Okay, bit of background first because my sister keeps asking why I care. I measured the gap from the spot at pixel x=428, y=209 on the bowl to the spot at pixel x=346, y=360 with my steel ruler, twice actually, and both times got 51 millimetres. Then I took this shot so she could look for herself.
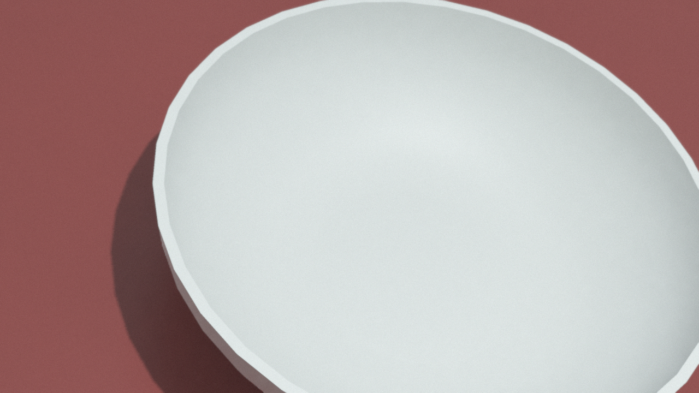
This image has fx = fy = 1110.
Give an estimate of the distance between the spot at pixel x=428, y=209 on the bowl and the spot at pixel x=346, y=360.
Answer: No need to estimate: it's 51 millimetres.
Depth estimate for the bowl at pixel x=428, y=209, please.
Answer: 279 millimetres from the camera.
